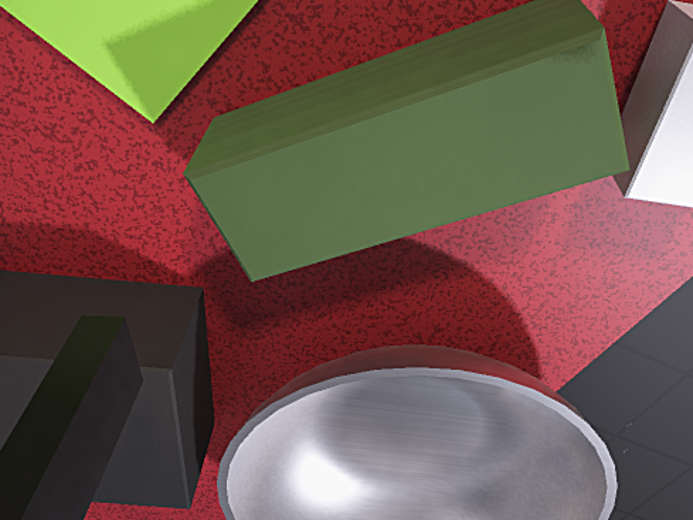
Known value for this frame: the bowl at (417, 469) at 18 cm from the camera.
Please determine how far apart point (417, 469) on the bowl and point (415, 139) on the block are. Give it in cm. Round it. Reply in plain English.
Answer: I get 11 cm.
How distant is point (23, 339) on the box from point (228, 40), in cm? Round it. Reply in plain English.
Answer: 7 cm
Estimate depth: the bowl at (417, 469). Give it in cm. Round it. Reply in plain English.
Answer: No need to estimate: it's 18 cm.
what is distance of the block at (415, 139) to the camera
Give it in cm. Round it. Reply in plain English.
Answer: That's 10 cm.
